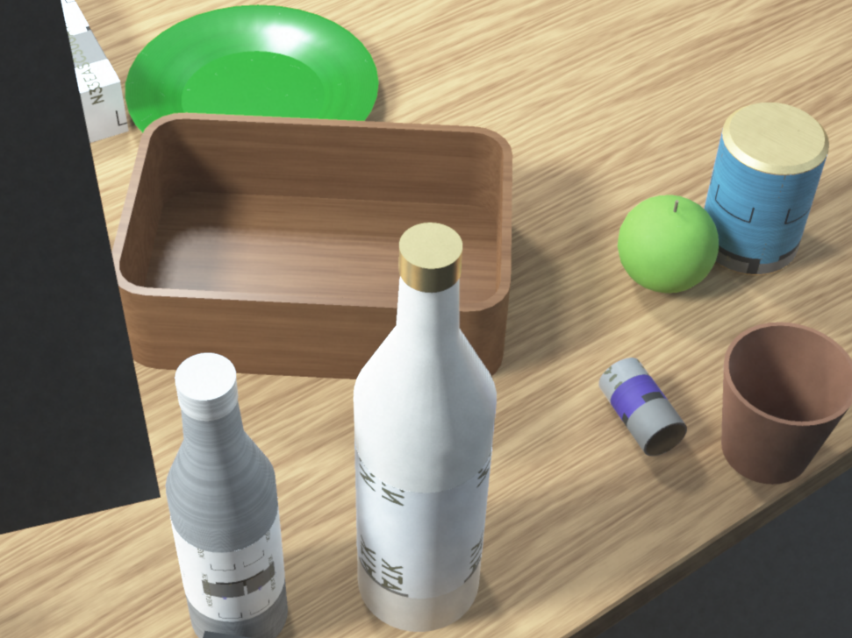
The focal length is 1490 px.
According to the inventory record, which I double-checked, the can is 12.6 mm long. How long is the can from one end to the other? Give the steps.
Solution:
12.6 mm can't be right, so I'll go by the picture.
Distance from the camera ≈ 107.3 cm
Edges: (737, 272), (785, 104)
Apparent size = sqrt((785 - 737)^2 + (272 - 104)^2) = 175 px
True size = distance from the camera * apparent size / focal length = 107.3 * 175 / 1490 = 12.6 cm
